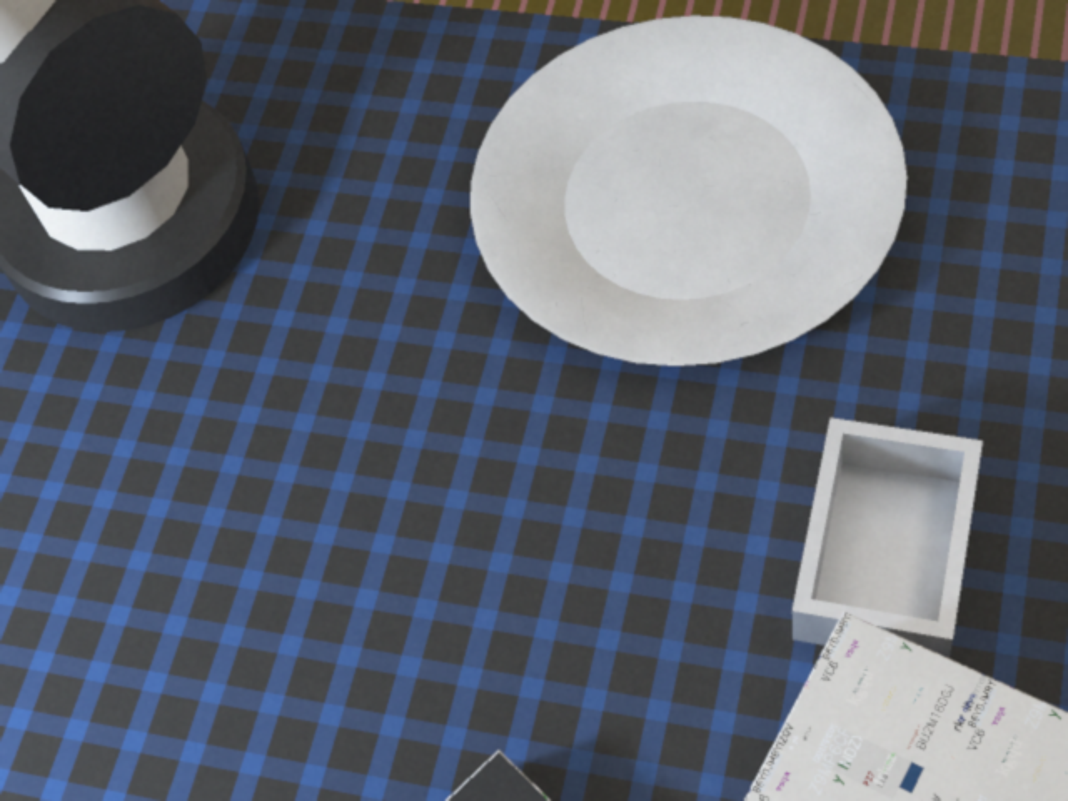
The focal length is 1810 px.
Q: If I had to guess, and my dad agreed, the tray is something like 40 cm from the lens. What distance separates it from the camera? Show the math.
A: Actual size ≈ 6.7 cm
Opposite edges: (810, 528), (965, 552)
Apparent size = √((965 − 810)² + (552 − 528)²) = 157 px
Distance = focal length × actual size ÷ apparent size = 1810 × 6.7 ÷ 157 = 77.2 cm
